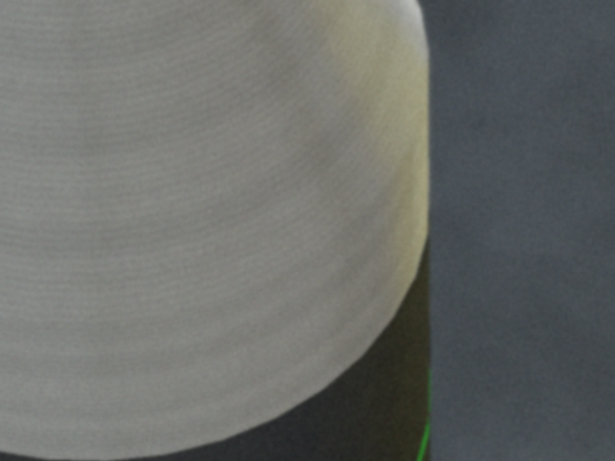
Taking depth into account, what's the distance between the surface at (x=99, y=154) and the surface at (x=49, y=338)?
I get 17mm.
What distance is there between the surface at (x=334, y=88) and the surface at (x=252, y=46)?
~10mm
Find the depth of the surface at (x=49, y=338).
Approximately 349mm.
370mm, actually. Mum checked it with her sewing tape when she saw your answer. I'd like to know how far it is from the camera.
The stated value is 370mm.
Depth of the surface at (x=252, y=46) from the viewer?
It's 363mm away.
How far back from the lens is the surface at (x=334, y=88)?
371mm.
